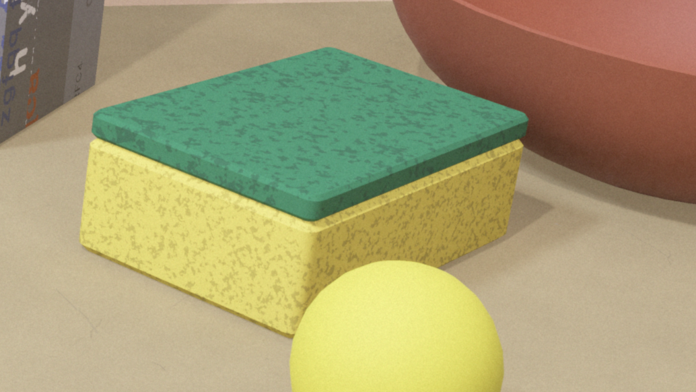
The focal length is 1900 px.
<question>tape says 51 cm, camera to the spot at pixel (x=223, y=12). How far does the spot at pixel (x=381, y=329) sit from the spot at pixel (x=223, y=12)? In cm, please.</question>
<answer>Approx. 25.1cm.</answer>
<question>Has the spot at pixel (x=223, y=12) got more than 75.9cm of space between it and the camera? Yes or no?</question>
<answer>No.</answer>
